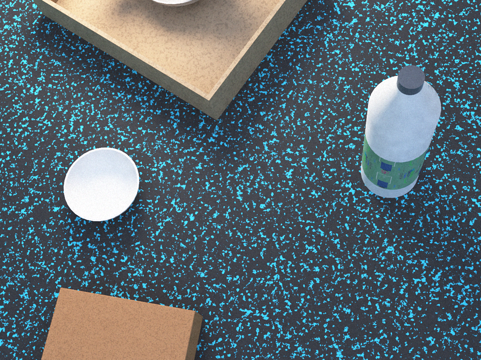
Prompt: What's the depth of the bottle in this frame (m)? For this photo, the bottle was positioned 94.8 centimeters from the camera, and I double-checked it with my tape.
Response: 0.948 meters

